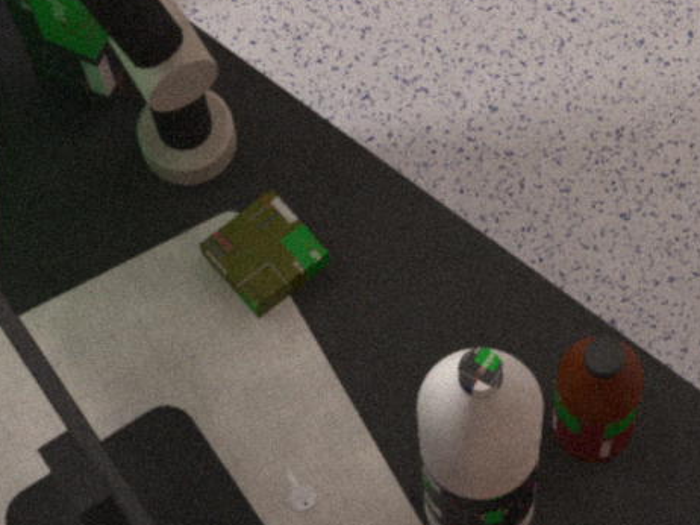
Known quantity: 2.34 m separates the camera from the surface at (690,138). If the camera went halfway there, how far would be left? 1.17 m
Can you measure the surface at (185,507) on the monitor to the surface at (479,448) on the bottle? 0.31 m
